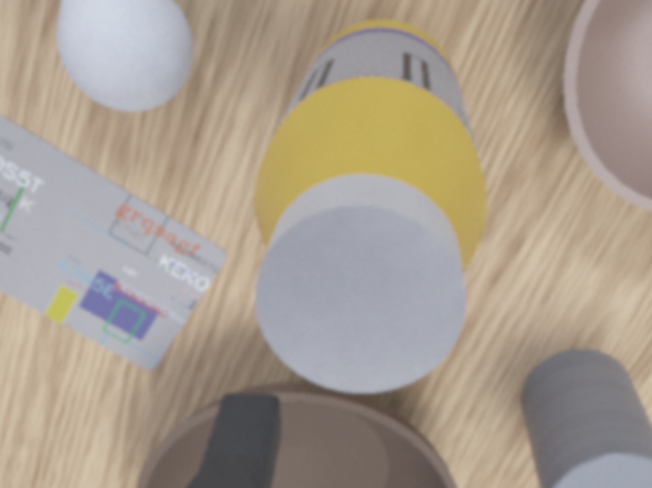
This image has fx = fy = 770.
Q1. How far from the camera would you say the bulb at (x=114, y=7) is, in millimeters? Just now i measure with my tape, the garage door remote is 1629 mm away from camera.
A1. 191 mm

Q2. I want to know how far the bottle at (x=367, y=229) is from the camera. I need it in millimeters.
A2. 105 mm

